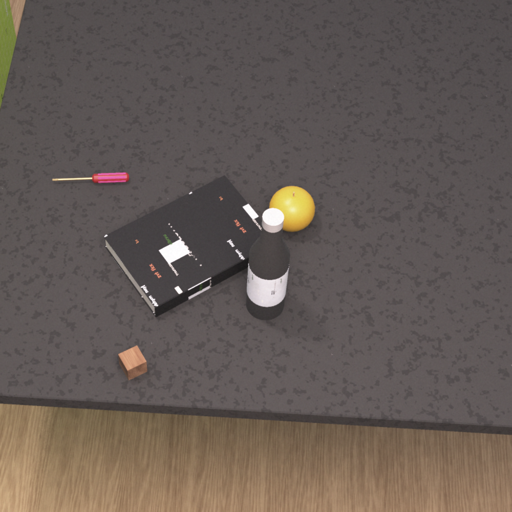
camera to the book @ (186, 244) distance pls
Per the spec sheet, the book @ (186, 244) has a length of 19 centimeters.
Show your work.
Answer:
True span = 19.0 cm, as given
Opposite edges: (127, 278), (252, 210)
Span in pixels = sqrt((252 - 127)^2 + (278 - 210)^2) = 142 px
Focal length ≈ 1110 px
Distance = focal length * true span / span in pixels = 1110 * 19.0 / 142 = 148.5 cm
